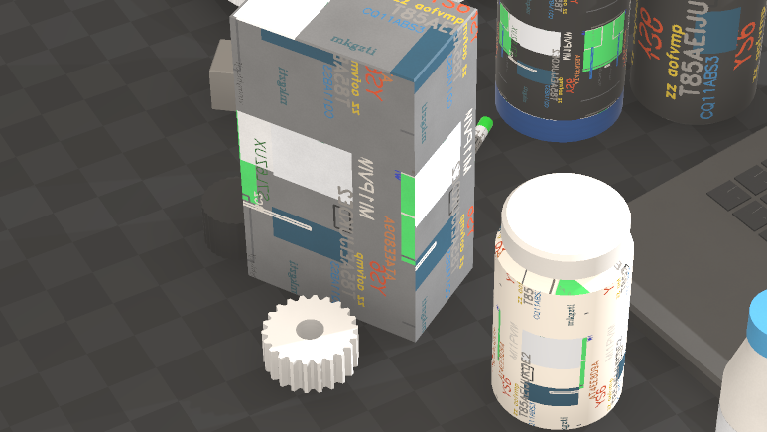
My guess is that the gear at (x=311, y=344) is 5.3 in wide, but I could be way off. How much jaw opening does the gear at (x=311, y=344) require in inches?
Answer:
1.7 in
